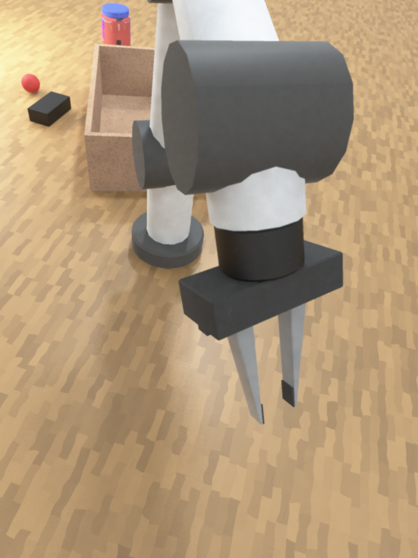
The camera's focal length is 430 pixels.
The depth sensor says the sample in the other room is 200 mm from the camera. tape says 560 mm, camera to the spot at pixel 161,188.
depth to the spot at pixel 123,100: 955 mm
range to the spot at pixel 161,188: 560 mm
